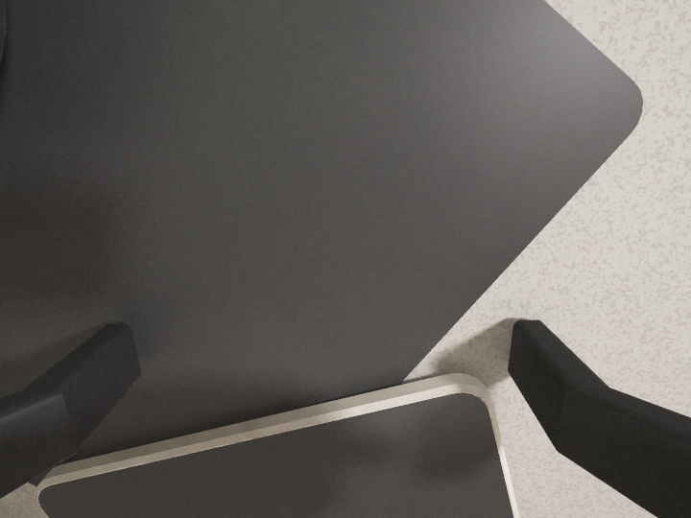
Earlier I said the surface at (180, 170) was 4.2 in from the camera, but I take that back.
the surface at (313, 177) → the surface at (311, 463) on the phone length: 3.4 in.
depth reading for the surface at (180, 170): 4.1 in.
